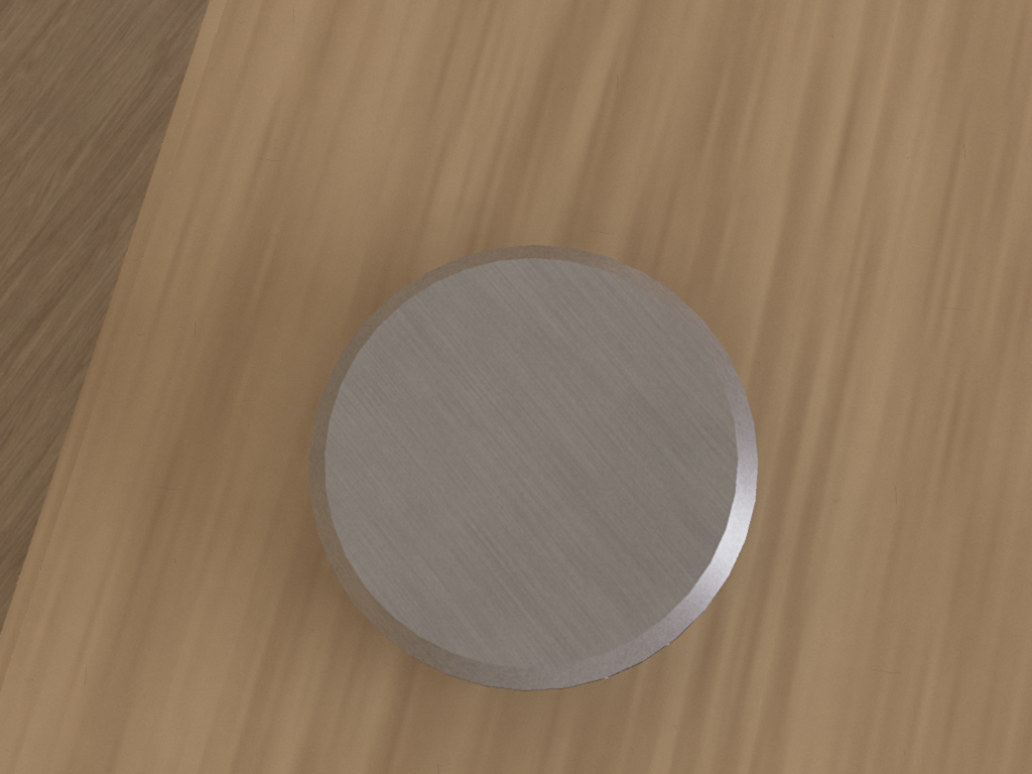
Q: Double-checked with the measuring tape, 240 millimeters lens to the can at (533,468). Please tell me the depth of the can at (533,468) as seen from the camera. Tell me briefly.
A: Using the given value, 240 millimeters.
